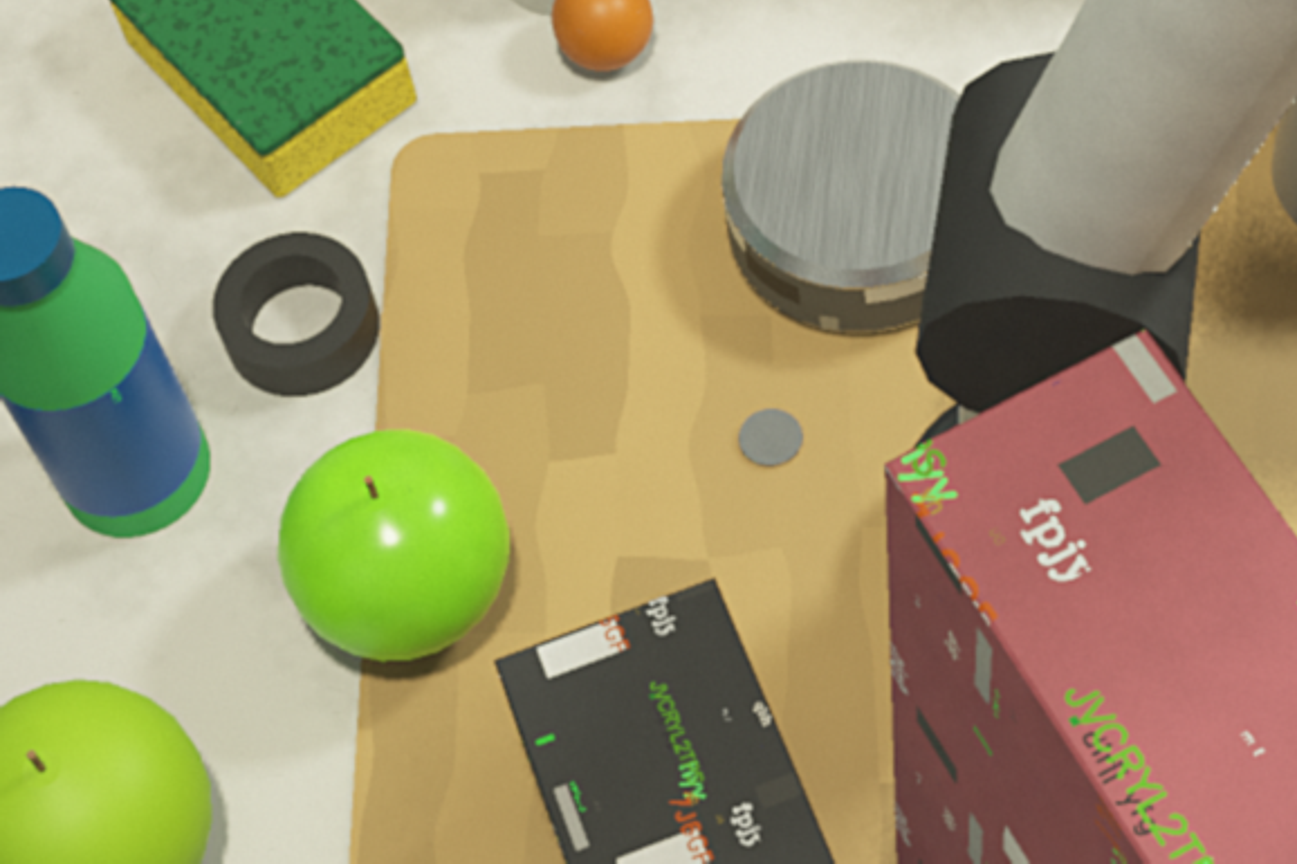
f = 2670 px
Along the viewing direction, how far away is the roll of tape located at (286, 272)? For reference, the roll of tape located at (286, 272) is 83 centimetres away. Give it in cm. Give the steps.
Depth ≈ 83.0 cm (from the question)
Answer: 83.0 cm
